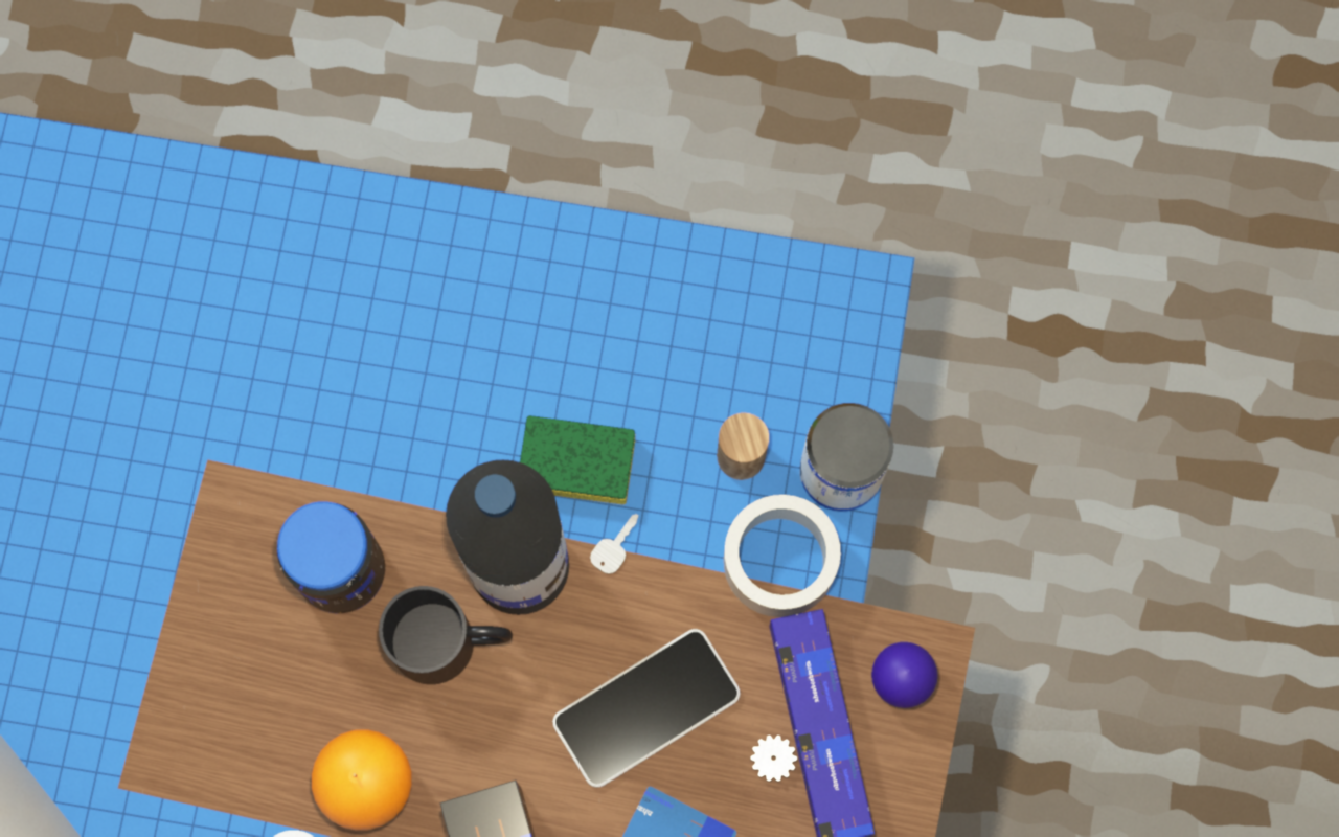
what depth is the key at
2.08 m.
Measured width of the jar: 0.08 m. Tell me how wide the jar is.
0.08 m.
